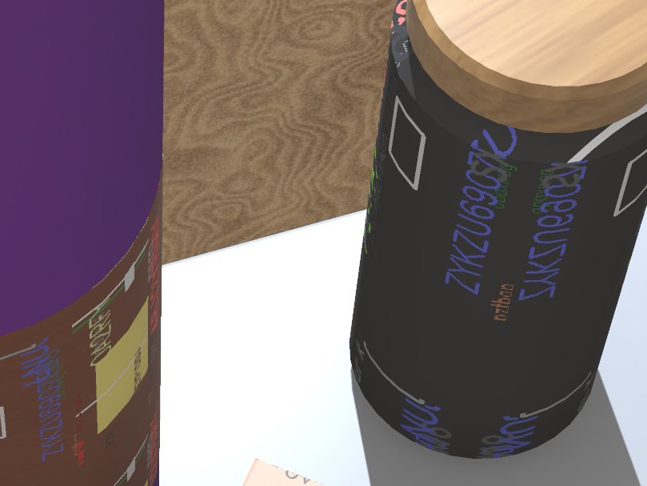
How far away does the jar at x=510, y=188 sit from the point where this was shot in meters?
About 0.515 m.
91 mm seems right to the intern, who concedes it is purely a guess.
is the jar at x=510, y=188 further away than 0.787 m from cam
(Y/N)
N.
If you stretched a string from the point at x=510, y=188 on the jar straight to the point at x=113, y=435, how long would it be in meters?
About 0.097 m.
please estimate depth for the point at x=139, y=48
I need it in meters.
About 0.417 m.
